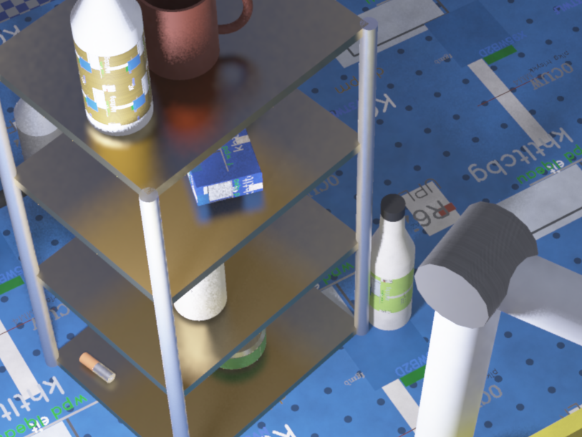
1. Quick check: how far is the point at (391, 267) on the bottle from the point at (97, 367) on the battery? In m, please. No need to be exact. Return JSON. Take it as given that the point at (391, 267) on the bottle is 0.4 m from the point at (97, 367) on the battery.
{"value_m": 0.4}
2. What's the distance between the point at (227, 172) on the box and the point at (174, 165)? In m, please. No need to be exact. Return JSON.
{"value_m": 0.2}
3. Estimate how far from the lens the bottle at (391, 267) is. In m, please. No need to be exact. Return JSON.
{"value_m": 2.2}
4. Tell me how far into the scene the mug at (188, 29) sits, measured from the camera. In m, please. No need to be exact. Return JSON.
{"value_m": 1.8}
